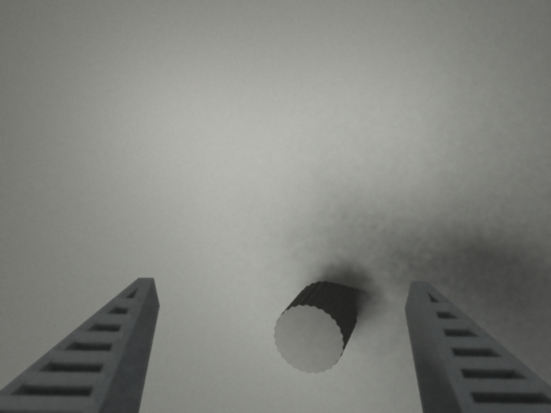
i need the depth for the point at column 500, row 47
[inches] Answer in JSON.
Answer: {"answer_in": 7.3}
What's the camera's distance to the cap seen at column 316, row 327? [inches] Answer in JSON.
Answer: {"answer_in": 7.8}
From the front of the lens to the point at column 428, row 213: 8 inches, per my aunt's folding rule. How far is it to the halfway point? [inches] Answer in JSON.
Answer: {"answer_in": 4}
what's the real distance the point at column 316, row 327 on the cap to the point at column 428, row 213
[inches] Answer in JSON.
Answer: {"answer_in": 2.6}
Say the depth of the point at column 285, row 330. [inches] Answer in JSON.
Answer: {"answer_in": 7.9}
